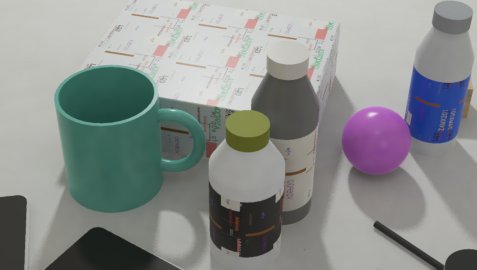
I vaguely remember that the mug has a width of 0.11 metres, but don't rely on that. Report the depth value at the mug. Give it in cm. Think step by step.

True size ≈ 10.8 cm
Endpoints: (61, 146), (199, 124)
Size in pixels = √((199 − 61)² + (146 − 124)²) = 140 px
Focal length ≈ 830 px
Depth = focal length × true size / size in pixels = 830 × 10.8 / 140 = 64.0 cm
